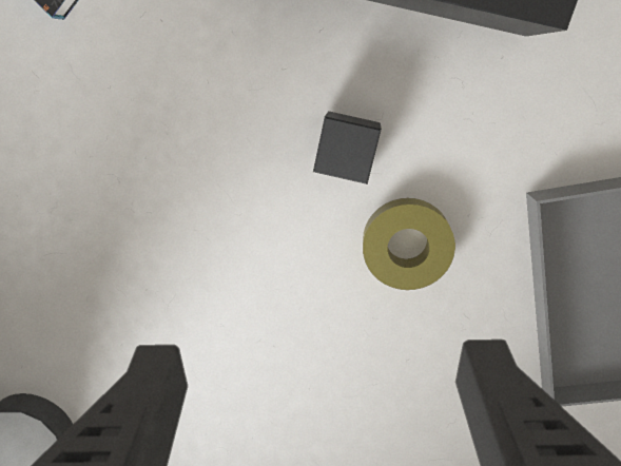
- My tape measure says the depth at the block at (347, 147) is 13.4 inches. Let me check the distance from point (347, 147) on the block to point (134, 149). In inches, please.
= 6.9
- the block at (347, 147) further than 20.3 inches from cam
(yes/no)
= No
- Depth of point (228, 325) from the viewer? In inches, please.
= 17.4
